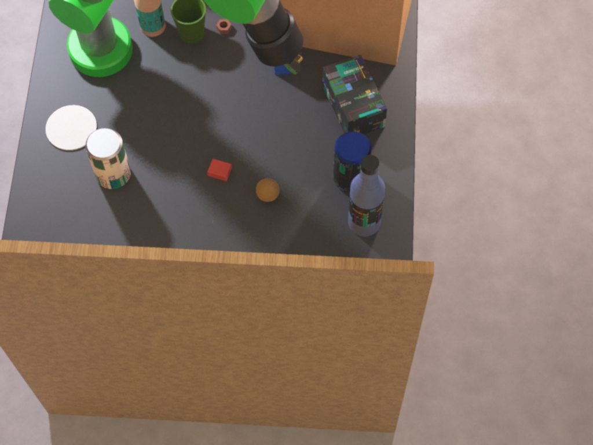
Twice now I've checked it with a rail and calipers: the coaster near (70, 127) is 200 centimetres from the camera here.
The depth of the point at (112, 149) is 186 centimetres.
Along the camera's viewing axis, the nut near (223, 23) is 208 centimetres out.
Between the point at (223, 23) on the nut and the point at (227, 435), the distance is 79 centimetres.
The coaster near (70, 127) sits 200 centimetres from the camera.
